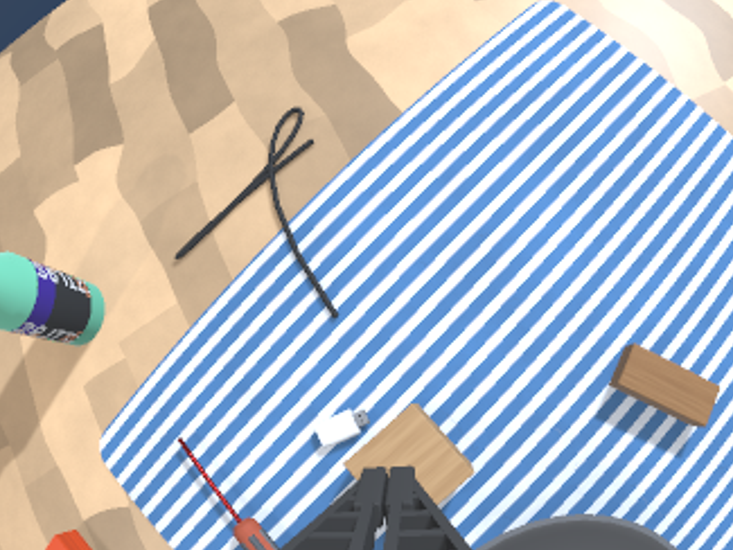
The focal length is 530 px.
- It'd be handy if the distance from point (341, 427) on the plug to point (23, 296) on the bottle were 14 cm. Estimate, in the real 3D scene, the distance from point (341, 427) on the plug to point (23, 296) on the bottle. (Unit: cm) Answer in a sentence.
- They're about 19 cm apart.
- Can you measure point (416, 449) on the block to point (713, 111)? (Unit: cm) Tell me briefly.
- Estimated: 30 cm.
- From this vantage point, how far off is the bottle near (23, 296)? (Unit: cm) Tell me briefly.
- Estimated at 25 cm.
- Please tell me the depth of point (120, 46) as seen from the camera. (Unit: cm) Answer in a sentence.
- It's about 39 cm away.
